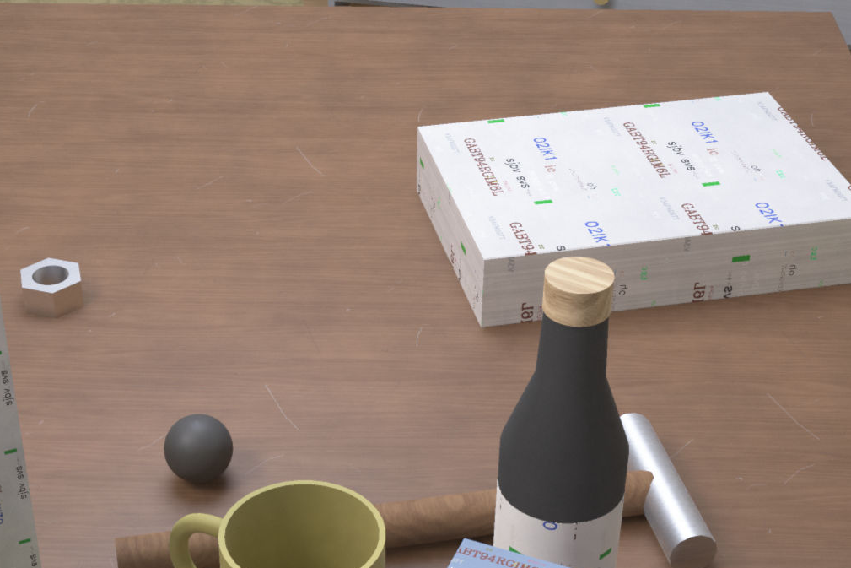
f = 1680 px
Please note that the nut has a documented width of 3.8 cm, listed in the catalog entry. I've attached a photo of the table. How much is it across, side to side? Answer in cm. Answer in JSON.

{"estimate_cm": 3.8}

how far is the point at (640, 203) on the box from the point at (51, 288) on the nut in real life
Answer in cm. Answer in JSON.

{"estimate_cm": 39.7}

